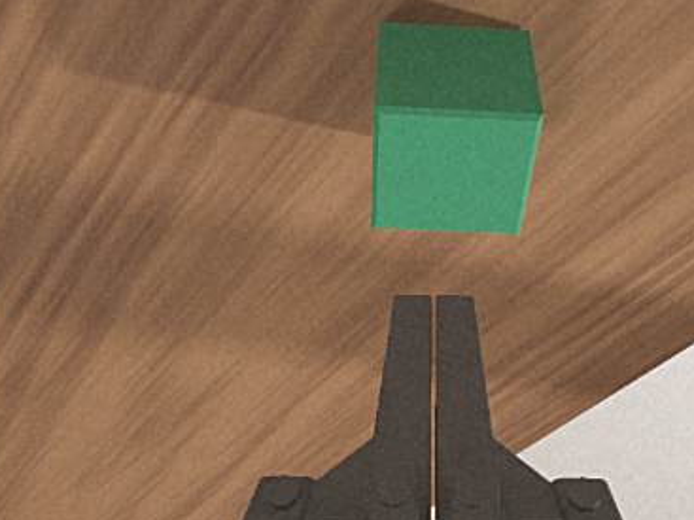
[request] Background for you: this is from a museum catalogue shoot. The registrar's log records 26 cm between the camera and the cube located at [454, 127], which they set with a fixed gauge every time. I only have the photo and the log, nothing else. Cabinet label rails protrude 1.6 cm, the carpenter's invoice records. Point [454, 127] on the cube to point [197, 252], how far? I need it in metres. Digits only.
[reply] 0.166
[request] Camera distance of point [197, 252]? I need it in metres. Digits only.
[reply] 0.387
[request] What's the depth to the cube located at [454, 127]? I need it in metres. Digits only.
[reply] 0.26
